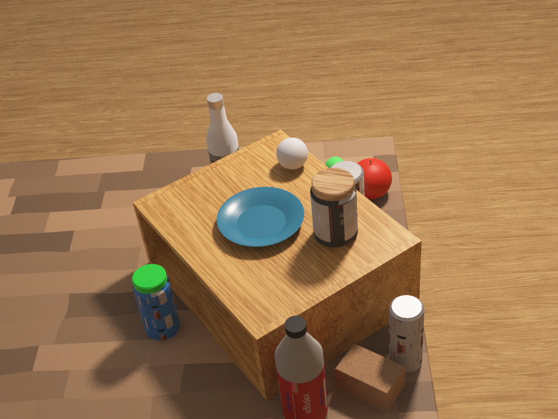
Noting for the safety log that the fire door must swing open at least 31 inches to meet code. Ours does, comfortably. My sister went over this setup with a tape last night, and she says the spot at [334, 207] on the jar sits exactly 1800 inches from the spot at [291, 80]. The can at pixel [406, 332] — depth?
49.9 inches
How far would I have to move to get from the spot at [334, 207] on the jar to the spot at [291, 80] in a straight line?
Roughly 80.1 inches. The 1800 inches figure must have the wrong number or unit.
